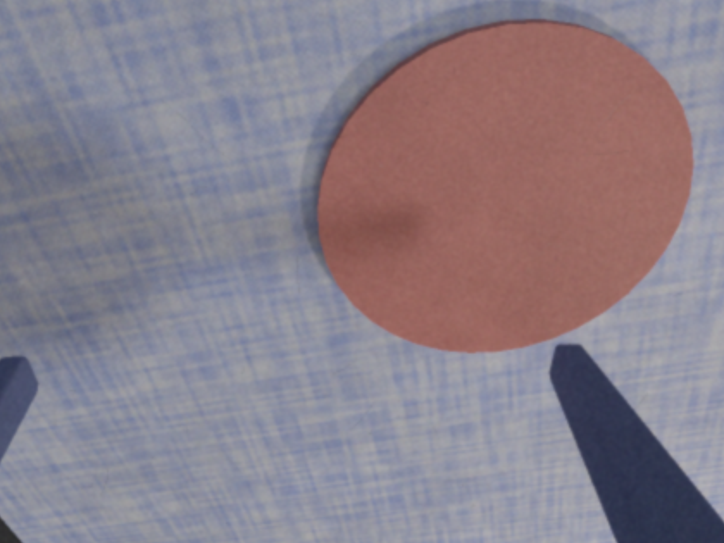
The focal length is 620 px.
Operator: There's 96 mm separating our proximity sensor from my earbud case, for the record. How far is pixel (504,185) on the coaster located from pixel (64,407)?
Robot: Roughly 161 mm.
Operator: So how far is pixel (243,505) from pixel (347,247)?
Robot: About 130 mm apart.
